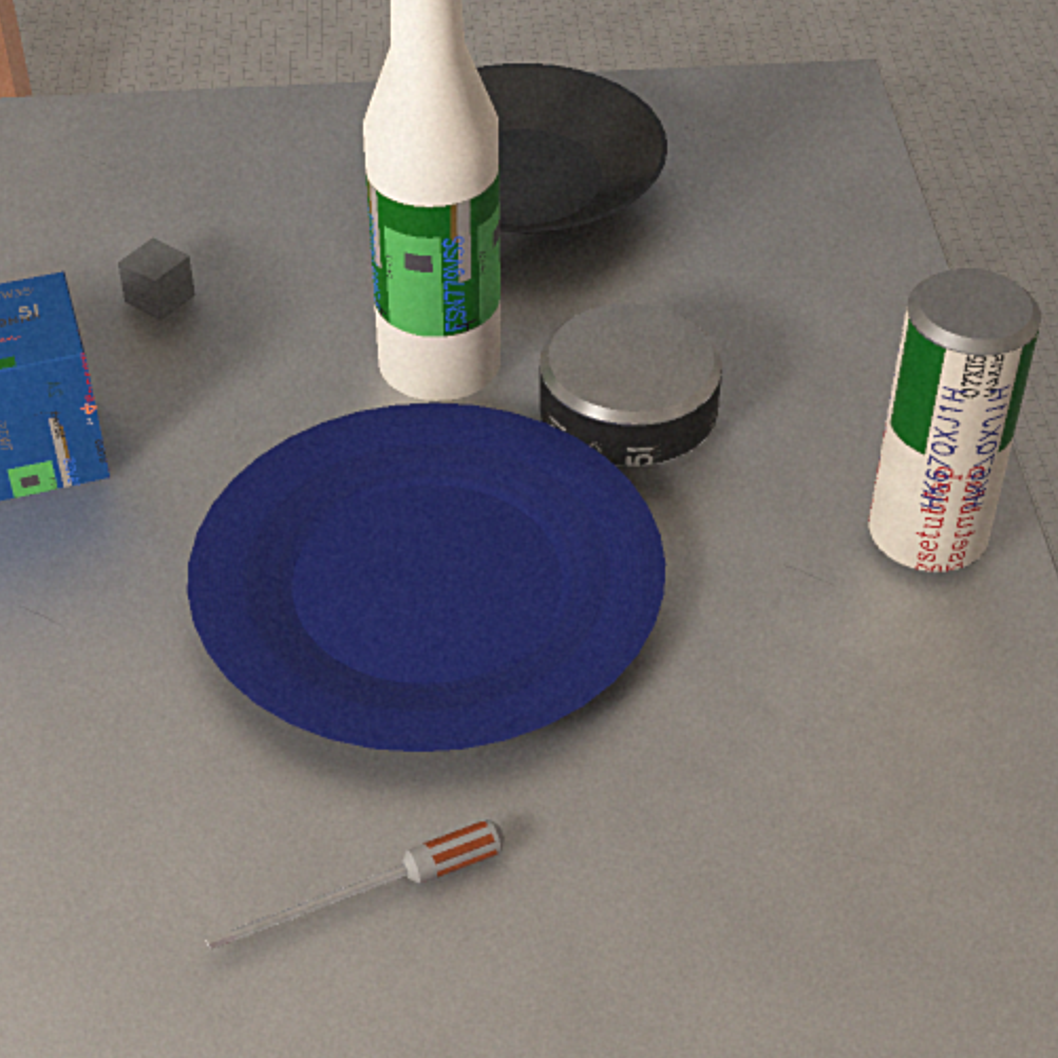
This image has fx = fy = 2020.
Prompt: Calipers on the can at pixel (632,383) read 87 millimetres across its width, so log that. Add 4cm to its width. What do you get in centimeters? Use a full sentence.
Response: That would be 12.7cm.

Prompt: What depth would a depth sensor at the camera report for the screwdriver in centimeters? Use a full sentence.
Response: The z-distance from the camera to the screwdriver is 81cm.

